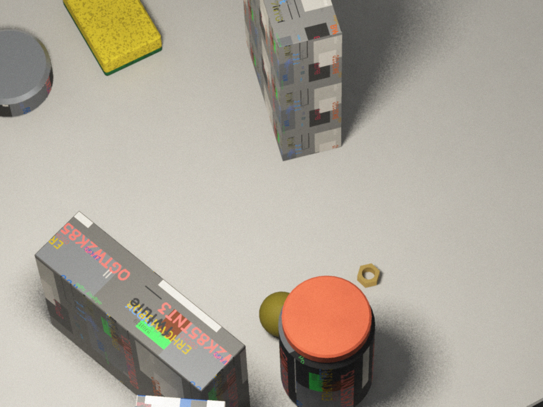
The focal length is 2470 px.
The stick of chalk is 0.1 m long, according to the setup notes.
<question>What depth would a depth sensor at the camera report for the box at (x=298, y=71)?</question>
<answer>It's about 2.27 m away.</answer>
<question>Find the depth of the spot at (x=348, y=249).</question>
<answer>2.38 m, roughly.</answer>
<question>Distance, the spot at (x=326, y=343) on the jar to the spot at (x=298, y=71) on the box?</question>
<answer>Roughly 0.26 m.</answer>
